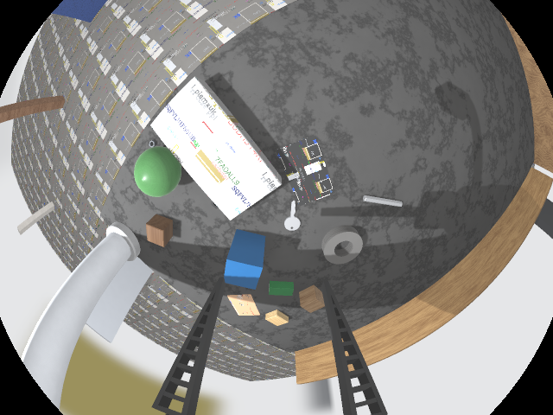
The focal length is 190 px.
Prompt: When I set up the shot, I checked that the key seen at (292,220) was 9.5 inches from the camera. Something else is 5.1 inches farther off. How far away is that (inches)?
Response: 14.6 inches

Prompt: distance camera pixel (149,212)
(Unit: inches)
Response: 9.5 inches

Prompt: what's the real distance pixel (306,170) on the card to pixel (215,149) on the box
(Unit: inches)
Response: 4.2 inches

